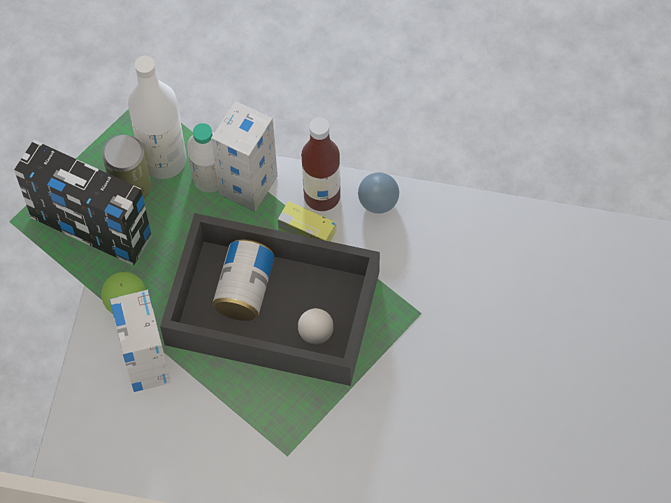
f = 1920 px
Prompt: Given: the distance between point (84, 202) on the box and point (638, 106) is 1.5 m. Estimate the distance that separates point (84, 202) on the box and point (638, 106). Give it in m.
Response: 1.5 m

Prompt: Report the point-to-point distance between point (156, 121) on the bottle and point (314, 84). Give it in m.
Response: 1.15 m

